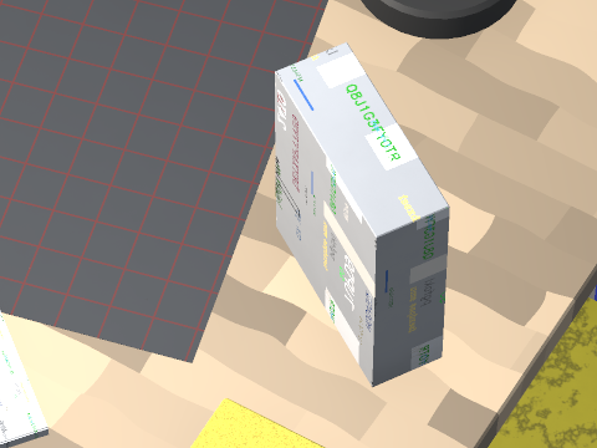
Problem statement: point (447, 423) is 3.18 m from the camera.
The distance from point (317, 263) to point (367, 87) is 0.17 m.
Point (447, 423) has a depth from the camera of 3.18 m.
